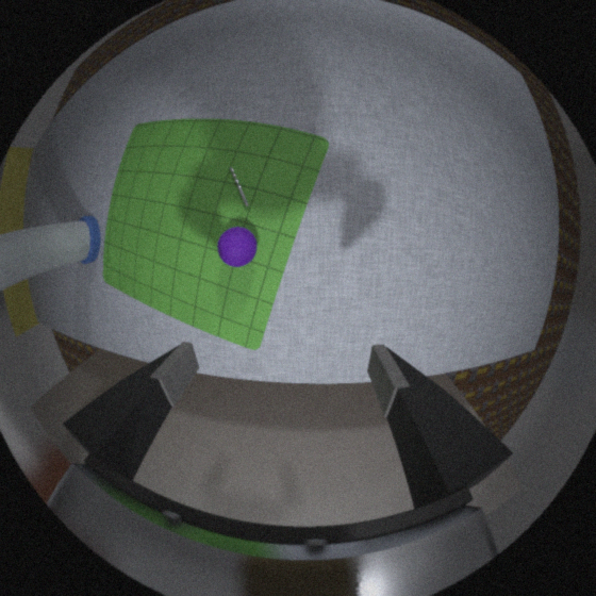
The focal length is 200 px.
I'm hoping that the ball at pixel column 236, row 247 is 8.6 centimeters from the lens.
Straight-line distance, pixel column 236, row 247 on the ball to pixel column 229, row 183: 9 centimeters.
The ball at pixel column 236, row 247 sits 18.3 centimeters from the camera.
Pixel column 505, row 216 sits 18 centimeters from the camera.
